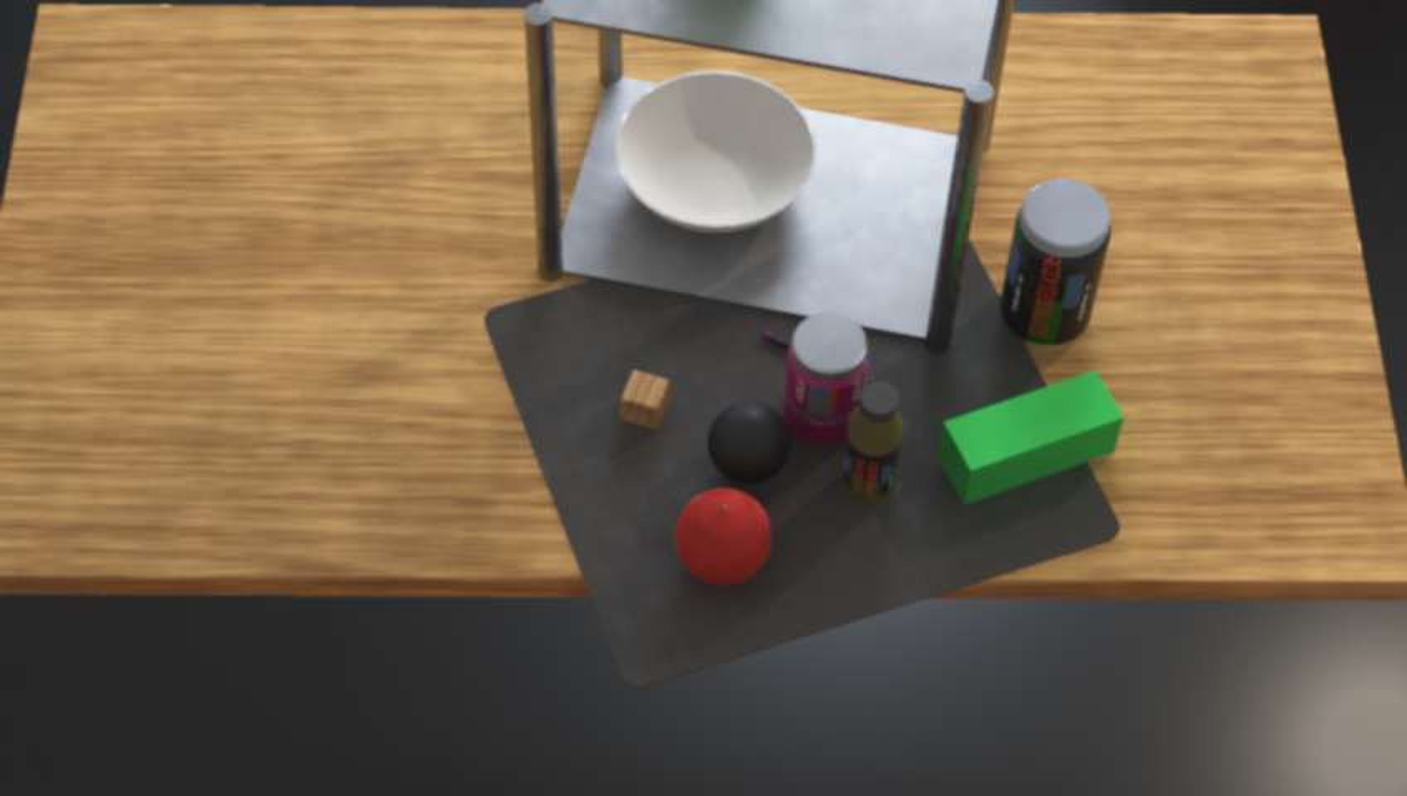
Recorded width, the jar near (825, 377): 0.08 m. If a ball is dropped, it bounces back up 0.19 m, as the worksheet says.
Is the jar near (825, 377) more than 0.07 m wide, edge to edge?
yes
